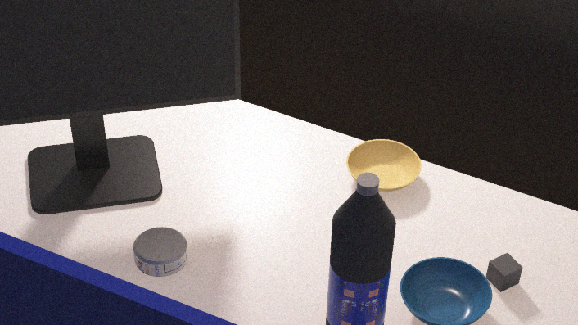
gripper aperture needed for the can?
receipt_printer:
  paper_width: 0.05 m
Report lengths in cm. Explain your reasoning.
Distance from the camera: about 171.5 cm
Endpoints: (133, 251), (187, 251)
Apparent size = 187 - 133 = 54 px
Focal length: about 1090 px
Actual size = distance from the camera * apparent size / focal length = 171.5 * 54 / 1090 = 8.5 cm
